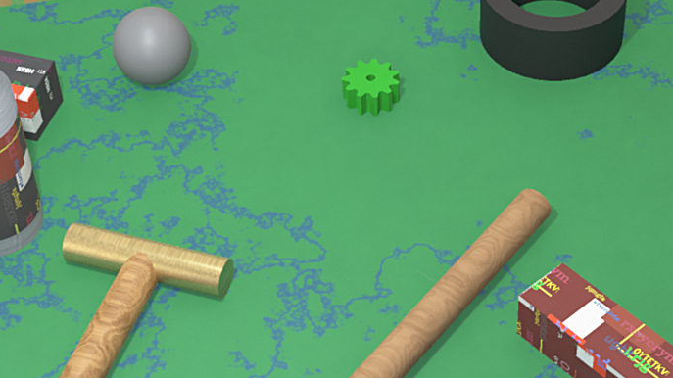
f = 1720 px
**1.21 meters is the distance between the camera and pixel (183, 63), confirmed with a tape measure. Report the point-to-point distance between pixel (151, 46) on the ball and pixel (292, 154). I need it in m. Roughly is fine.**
about 0.12 meters

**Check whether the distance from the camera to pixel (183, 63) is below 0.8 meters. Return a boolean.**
false

